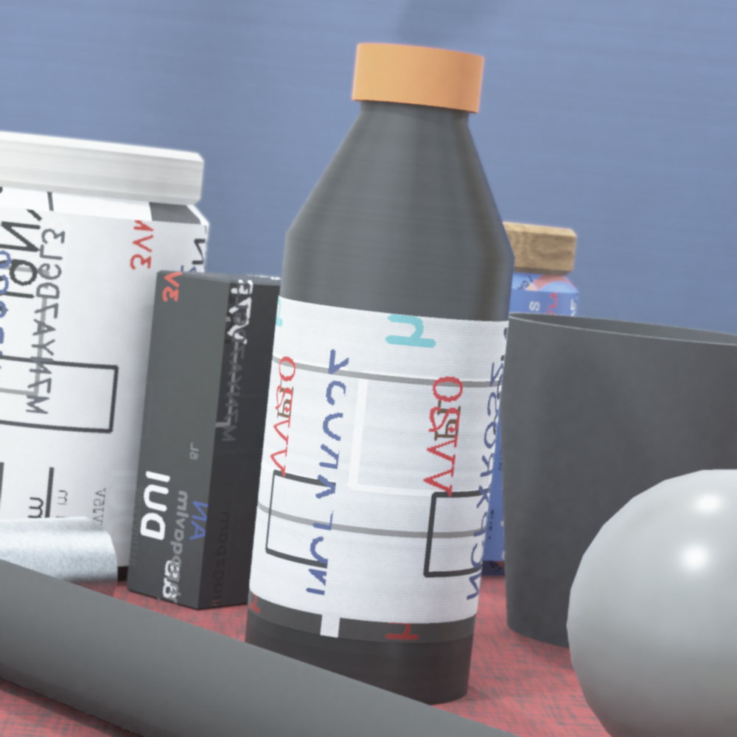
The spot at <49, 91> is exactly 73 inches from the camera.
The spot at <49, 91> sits 73 inches from the camera.
